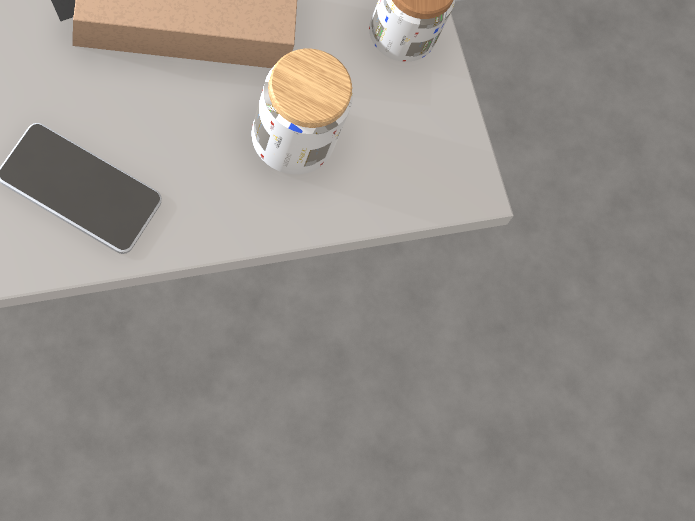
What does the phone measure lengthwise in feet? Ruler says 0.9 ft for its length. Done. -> 0.9 ft
